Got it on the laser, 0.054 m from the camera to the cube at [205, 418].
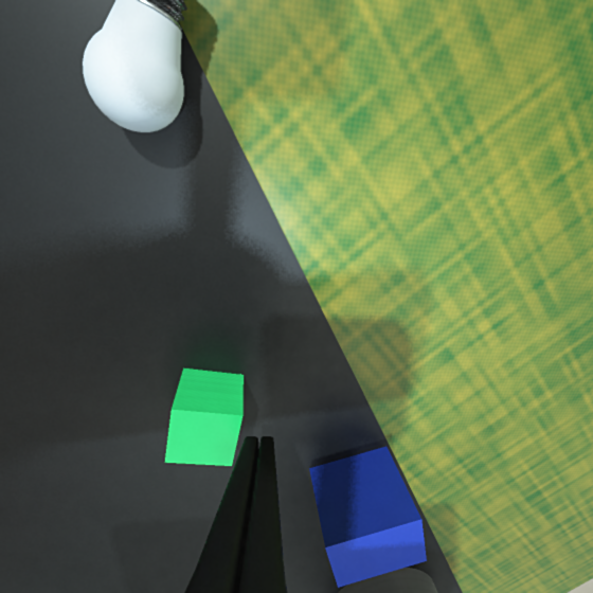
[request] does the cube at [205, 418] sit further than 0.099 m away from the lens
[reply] no
